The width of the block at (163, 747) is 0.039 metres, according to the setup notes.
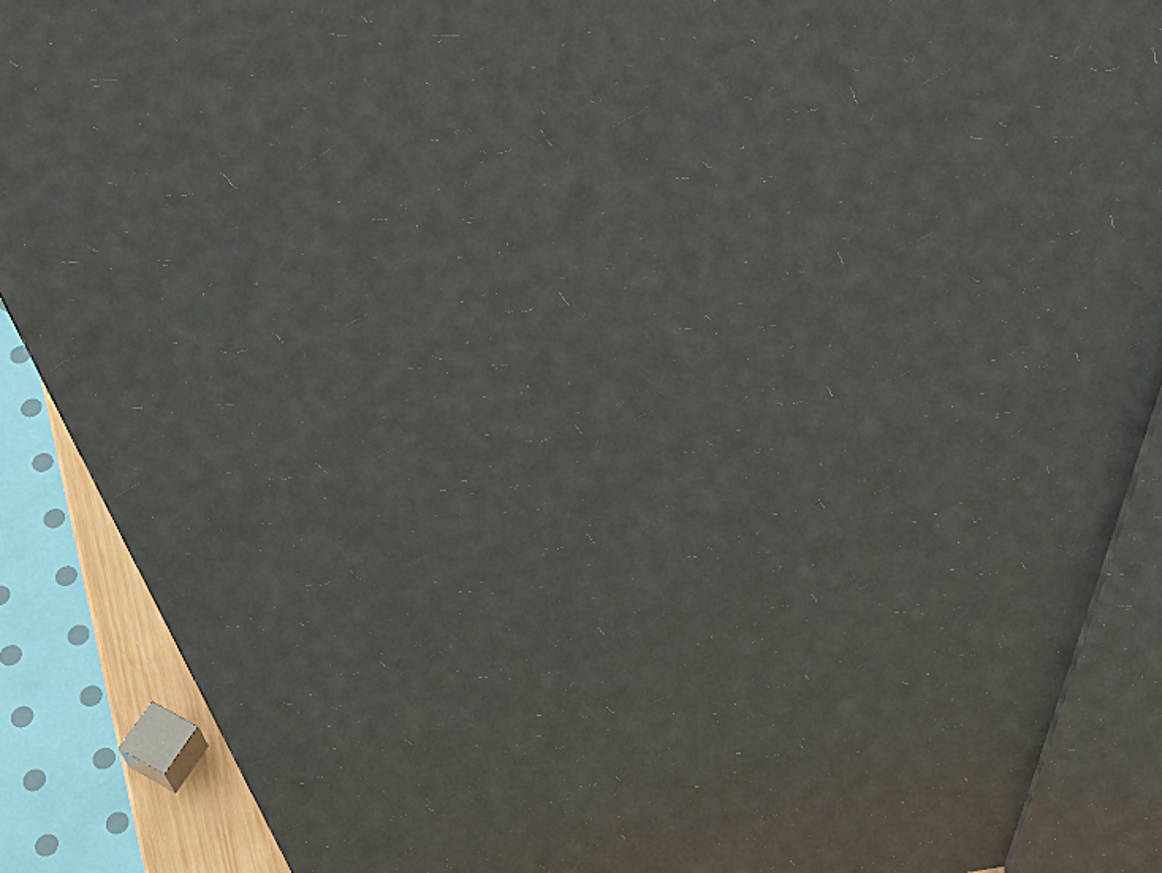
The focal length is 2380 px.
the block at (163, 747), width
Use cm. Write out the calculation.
True size = 3.9 cm (given)
So the width is 3.9 cm.
